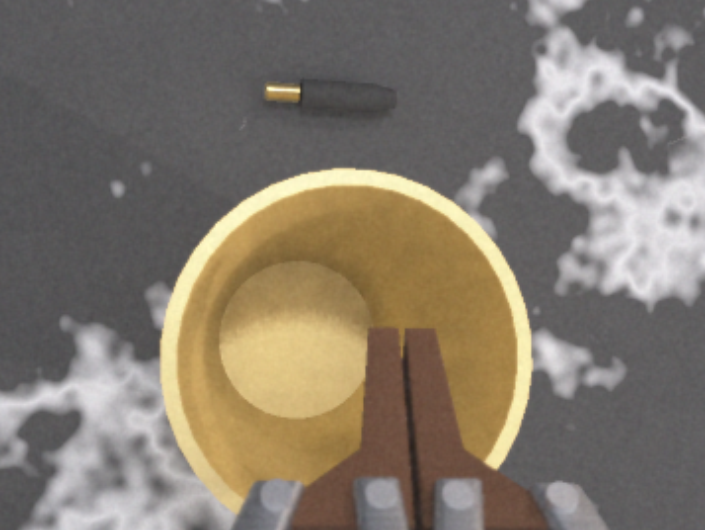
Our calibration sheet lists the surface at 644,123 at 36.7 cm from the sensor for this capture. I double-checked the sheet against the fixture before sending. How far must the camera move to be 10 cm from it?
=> 26.7 cm.
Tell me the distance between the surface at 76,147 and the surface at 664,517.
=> ~28.6 cm.
